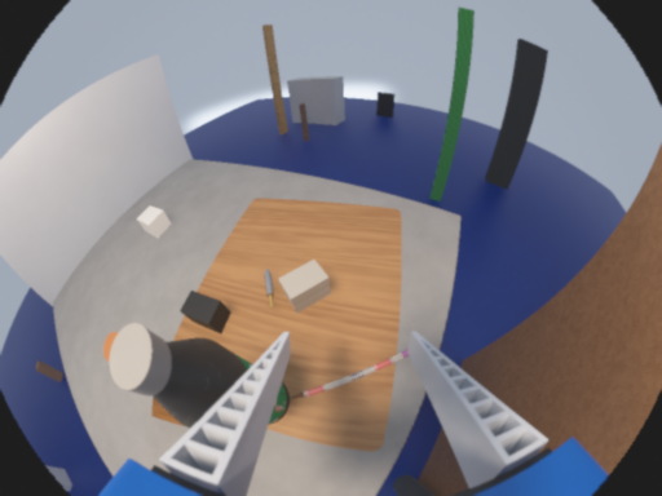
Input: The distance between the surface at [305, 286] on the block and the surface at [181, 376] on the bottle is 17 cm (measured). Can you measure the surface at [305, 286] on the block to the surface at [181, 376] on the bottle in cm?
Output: Straight line: 17 cm.
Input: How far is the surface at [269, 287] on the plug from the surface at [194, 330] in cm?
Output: I get 12 cm.
